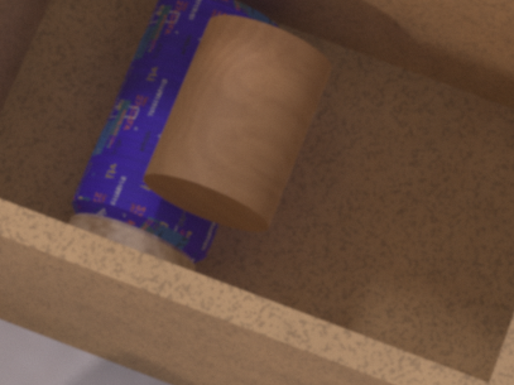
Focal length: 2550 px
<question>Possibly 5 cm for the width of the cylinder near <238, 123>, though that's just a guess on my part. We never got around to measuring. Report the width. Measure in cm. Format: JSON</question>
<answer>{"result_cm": 6}</answer>
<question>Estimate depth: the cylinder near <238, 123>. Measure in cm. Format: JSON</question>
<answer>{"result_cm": 113}</answer>
